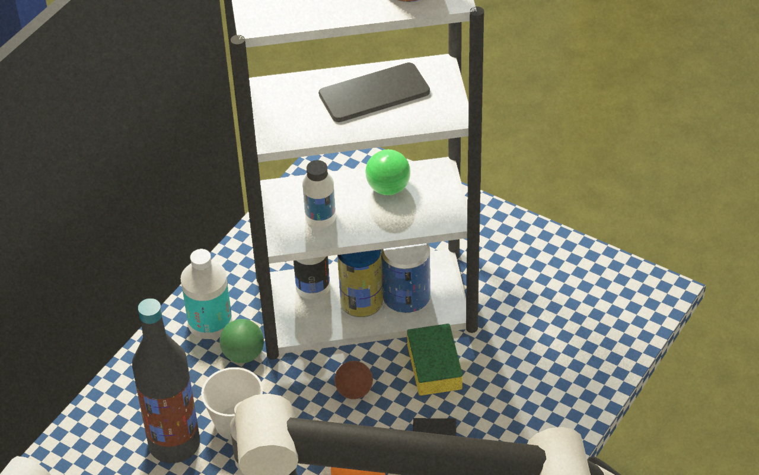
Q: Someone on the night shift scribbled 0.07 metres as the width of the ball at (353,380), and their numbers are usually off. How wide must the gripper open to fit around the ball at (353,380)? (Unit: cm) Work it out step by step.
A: Distance from the camera ≈ 263.7 cm
Edge pixels: (334, 380), (372, 380)
Span in pixels = 372 - 334 = 38 px
Focal length ≈ 1800 px
Physical span = distance from the camera * span in pixels / focal length = 263.7 * 38 / 1800 = 5.6 cm
